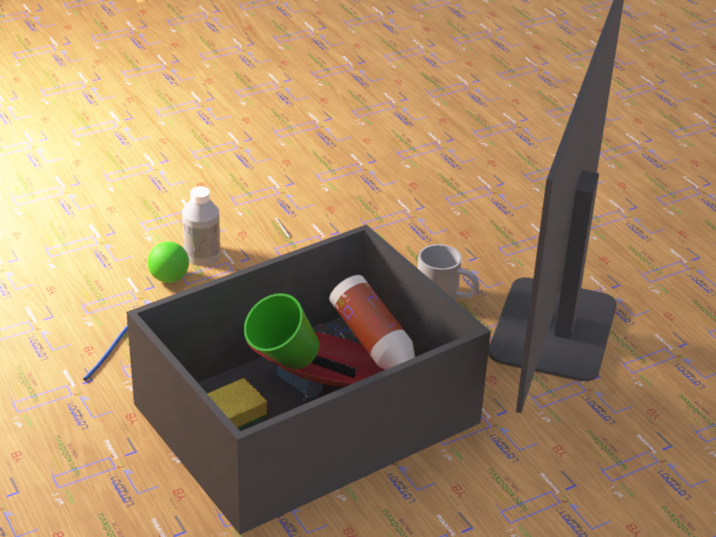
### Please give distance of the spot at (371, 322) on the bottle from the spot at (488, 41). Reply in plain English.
1.2 m or so.

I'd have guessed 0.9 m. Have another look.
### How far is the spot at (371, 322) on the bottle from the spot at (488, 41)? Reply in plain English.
Close to 1.2 m.

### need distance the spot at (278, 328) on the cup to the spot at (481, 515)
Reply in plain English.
It comes to 0.4 m.

